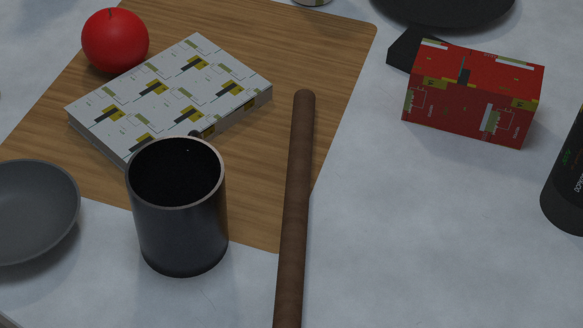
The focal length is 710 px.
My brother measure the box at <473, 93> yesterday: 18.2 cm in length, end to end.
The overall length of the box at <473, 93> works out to 18.2 cm.
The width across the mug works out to 10.9 cm.
